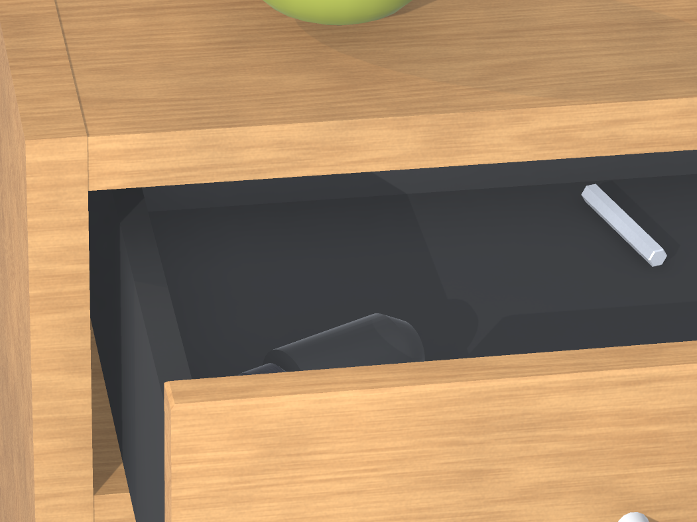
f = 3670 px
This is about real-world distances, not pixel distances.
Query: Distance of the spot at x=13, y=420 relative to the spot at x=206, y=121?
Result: 14.3cm
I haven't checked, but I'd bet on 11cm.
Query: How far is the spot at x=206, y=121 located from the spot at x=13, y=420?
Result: 14.3cm
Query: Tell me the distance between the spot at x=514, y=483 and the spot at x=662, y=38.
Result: 15.6cm
